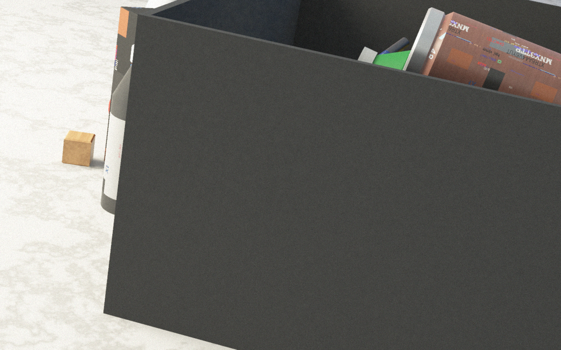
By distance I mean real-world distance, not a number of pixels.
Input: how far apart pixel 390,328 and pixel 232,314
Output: Around 11 centimeters, point to point.
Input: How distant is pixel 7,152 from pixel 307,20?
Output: Somewhere around 44.3 centimeters.
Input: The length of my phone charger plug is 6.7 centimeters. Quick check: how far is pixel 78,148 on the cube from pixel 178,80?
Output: Roughly 34.4 centimeters.
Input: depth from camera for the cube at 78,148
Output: 84.3 centimeters or so.
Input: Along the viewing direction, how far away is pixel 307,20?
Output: Approximately 109.9 centimeters.
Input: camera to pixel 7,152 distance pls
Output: Close to 85 centimeters.
